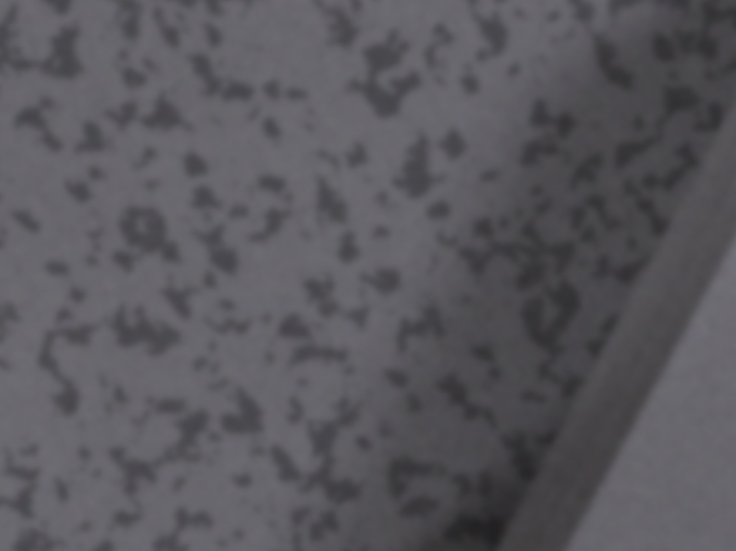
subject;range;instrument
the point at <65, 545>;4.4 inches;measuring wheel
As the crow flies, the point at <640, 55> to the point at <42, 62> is 1.9 inches.
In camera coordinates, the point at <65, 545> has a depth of 4.4 inches.
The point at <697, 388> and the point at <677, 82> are 1.4 inches apart.
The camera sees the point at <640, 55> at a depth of 3.6 inches.
